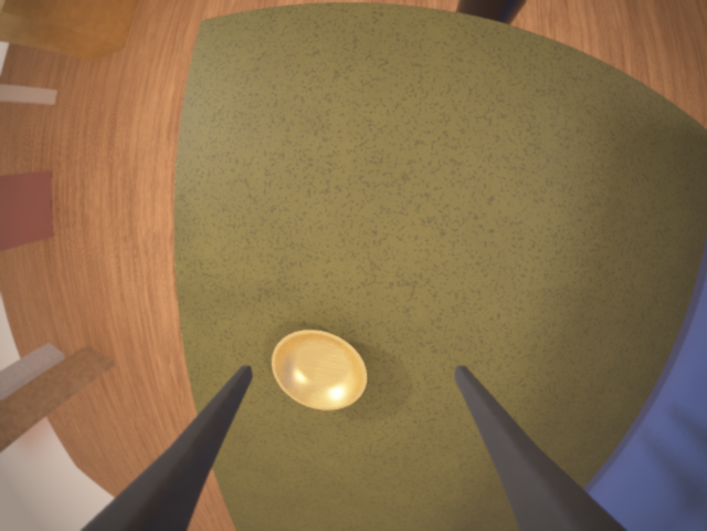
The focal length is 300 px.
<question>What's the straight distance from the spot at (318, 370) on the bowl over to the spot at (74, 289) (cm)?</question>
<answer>213.8 cm</answer>
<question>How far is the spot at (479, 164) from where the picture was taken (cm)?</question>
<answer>21.3 cm</answer>
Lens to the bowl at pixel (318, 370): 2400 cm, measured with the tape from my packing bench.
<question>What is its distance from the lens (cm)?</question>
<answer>That 2400 cm doesn't fit this picture. I'd estimate 27.7 cm.</answer>
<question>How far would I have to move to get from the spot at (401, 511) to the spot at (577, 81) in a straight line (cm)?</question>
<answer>56.7 cm</answer>
